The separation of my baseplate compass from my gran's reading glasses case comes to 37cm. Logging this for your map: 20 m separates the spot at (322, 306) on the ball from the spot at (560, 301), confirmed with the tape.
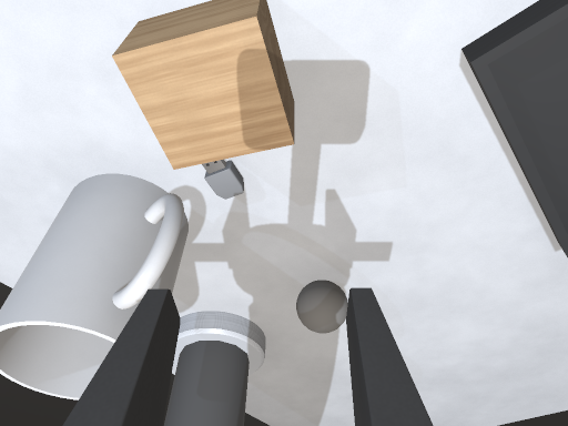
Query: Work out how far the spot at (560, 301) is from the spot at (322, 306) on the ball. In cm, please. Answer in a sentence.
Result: Roughly 20cm. The 20 m figure must have the wrong number or unit.
